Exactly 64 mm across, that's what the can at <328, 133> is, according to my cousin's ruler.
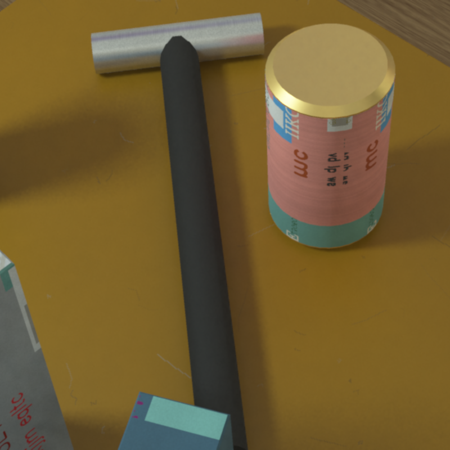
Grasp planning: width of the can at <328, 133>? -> 64 mm
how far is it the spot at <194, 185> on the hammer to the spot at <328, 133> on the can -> 113 mm
